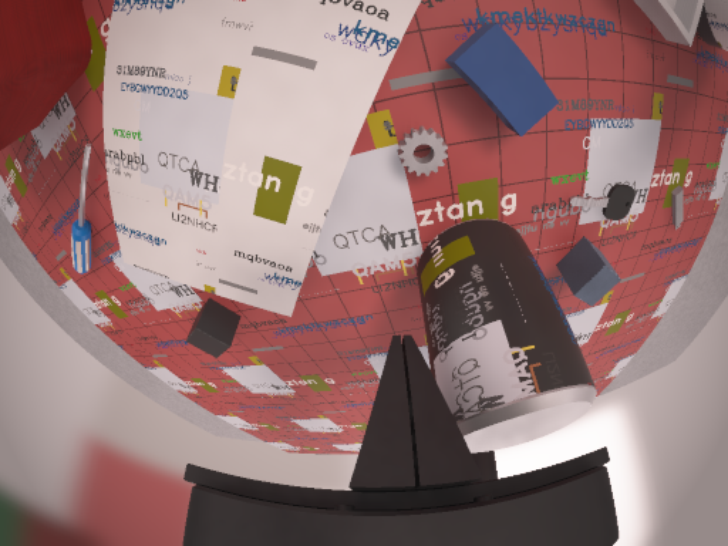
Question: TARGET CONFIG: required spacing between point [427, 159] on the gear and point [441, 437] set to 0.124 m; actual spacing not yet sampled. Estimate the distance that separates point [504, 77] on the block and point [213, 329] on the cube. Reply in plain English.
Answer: Straight-line distance, point [504, 77] on the block to point [213, 329] on the cube: 0.236 m.

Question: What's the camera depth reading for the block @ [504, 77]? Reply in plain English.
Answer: The block @ [504, 77] is at a depth of 0.088 m.

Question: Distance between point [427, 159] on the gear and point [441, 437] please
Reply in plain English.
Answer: Going straight from point [427, 159] on the gear to point [441, 437] covers 0.116 m.

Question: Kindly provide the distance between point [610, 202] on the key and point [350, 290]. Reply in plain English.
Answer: The direct distance between point [610, 202] on the key and point [350, 290] works out to 0.189 m.

